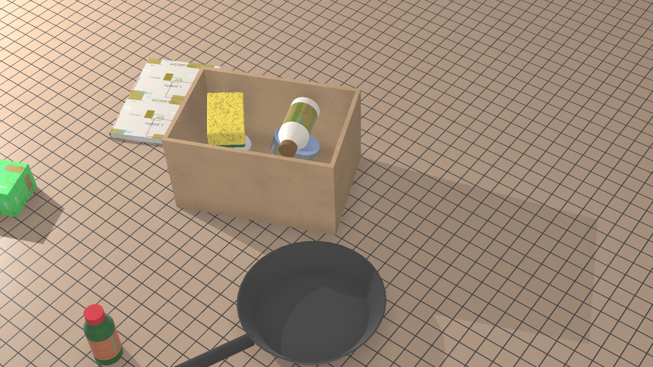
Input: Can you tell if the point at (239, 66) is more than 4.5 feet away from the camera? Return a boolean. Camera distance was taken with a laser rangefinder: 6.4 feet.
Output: True
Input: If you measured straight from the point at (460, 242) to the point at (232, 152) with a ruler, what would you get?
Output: Around 1.4 feet
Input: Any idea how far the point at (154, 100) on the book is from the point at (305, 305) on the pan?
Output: Around 2 feet
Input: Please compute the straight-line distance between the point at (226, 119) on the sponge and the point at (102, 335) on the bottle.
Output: Around 1.4 feet
